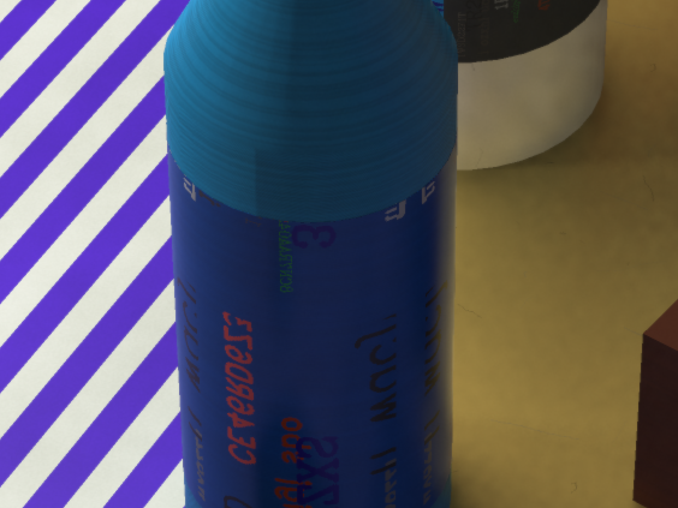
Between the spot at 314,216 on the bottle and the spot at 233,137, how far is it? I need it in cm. 2.8
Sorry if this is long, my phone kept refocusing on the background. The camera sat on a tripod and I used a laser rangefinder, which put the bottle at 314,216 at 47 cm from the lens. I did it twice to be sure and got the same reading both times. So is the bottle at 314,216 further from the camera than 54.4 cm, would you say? No.
